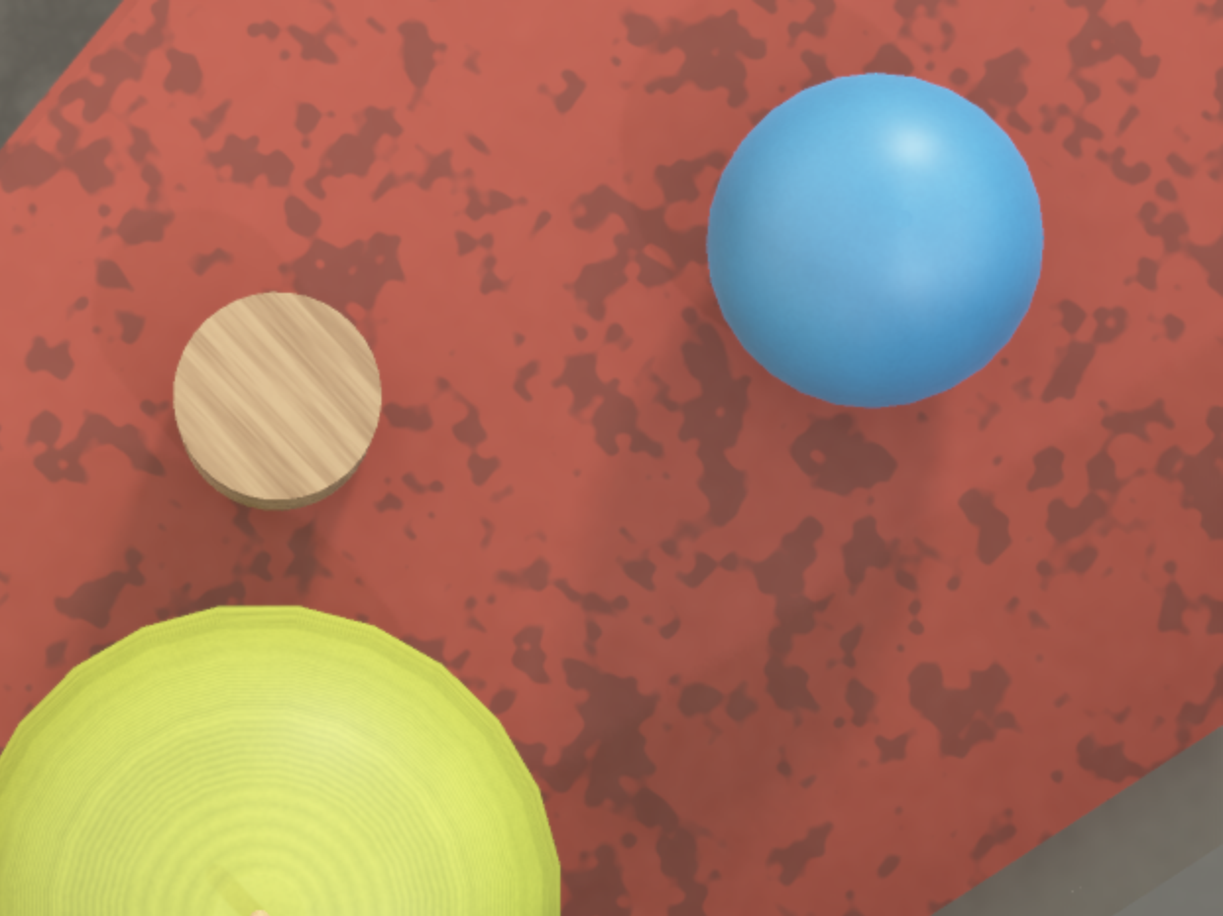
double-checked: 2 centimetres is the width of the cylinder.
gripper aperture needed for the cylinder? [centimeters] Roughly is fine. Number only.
2

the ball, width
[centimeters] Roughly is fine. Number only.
3

